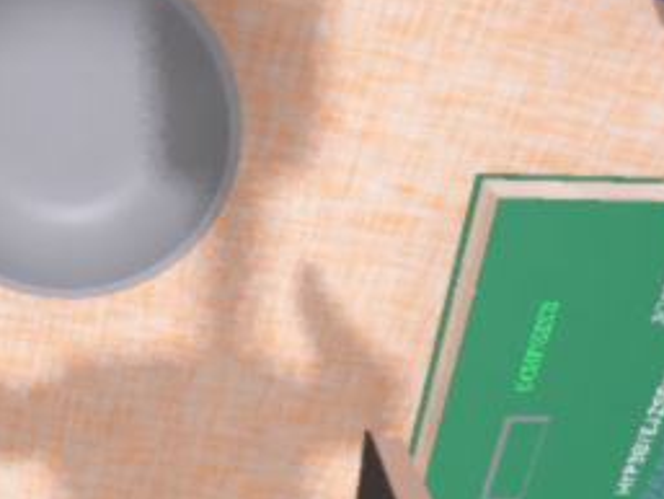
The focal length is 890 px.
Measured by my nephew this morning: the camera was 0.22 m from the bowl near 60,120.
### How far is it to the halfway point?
0.11 m

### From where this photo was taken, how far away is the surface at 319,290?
0.26 m

